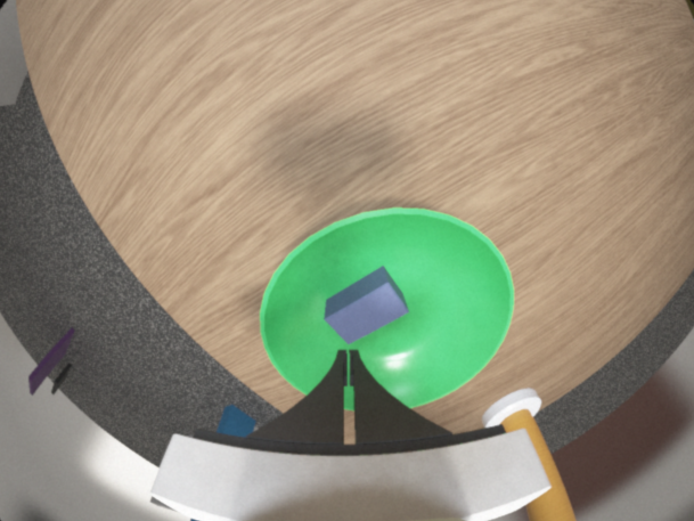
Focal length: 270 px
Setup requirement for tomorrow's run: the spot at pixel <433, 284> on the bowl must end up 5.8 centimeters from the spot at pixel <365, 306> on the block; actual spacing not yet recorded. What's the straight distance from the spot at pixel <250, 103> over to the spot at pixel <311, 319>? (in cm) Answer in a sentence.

It comes to 16.1 centimeters.

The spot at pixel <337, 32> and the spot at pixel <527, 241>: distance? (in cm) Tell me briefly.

Estimated: 20.7 centimeters.

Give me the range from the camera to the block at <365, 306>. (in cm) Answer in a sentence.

The block at <365, 306> sits about 17.2 centimeters away.

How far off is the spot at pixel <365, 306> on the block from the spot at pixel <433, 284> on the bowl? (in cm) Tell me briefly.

Roughly 6 centimeters.

